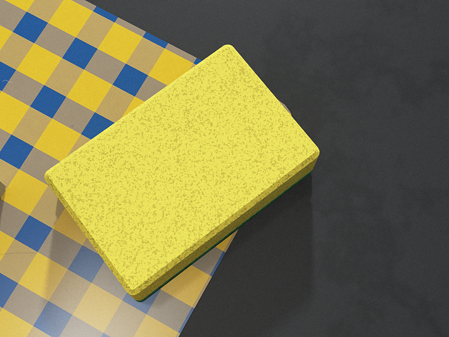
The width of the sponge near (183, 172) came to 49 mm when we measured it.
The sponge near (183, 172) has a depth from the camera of 229 mm.
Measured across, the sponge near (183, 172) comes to 49 mm.
